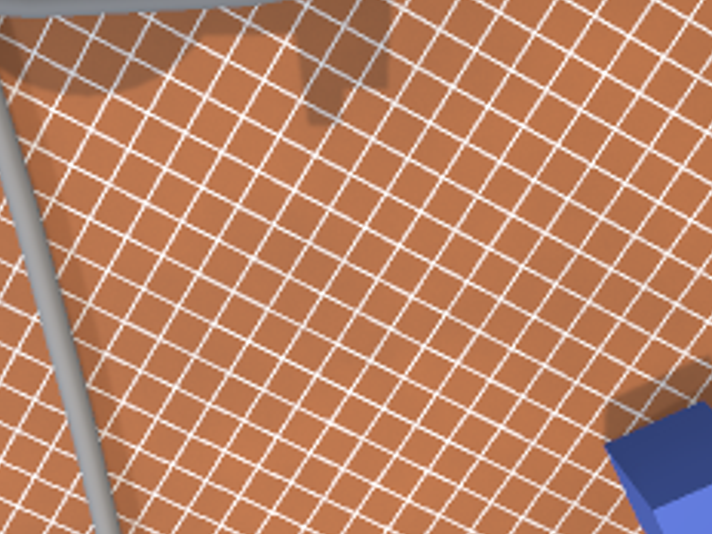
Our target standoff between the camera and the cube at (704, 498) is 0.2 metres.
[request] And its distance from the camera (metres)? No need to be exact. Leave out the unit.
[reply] 0.25
